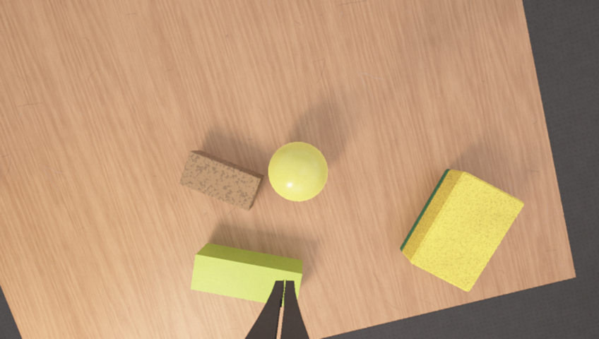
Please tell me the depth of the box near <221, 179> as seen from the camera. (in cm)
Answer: 25.1
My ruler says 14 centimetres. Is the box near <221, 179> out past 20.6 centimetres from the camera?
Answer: No.
